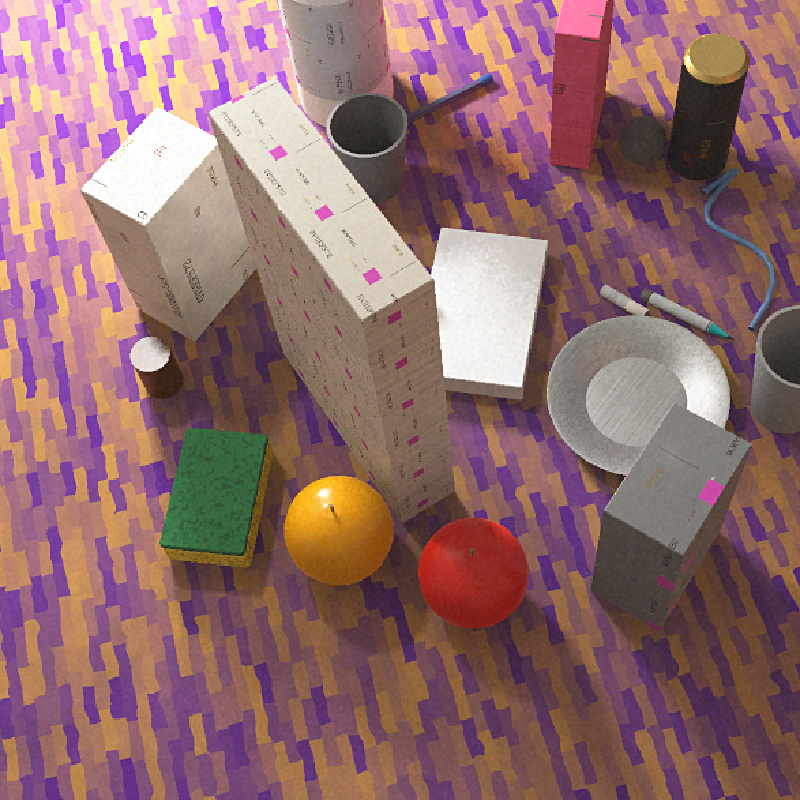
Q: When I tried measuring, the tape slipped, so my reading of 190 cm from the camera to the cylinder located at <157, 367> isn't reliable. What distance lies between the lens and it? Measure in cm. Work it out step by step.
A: True size ~ 5.3 cm
Edge pixels: (143, 340), (171, 396)
Apparent size = sqrt((171 - 143)**2 + (396 - 340)**2) = 63 px
Focal length ~ 1320 px
Depth = focal length * true size / apparent size = 1320 * 5.3 / 63 = 111.0 cm
